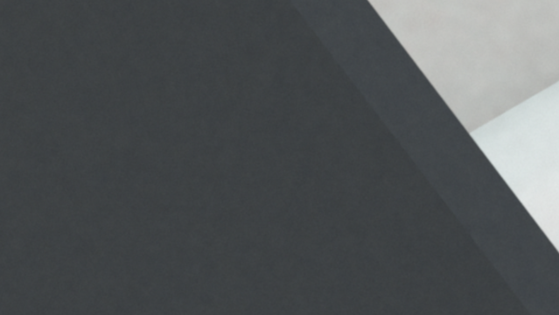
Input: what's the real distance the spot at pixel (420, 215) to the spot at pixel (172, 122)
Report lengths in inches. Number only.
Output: 1.7
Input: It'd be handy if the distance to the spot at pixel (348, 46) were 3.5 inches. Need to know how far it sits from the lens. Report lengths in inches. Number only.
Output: 25.3
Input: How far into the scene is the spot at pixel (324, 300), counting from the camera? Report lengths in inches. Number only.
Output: 26.2
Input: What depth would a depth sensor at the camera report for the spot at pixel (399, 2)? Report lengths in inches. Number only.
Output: 54.9
